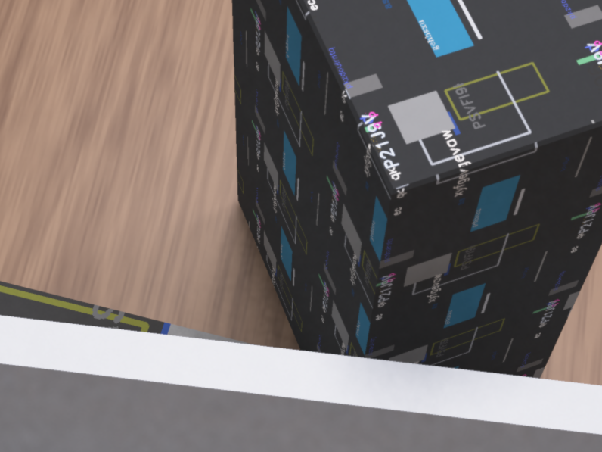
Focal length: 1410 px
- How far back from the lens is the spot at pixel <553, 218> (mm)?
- 332 mm or so.
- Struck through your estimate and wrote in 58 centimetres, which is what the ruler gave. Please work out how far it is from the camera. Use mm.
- The depth is 580 mm.
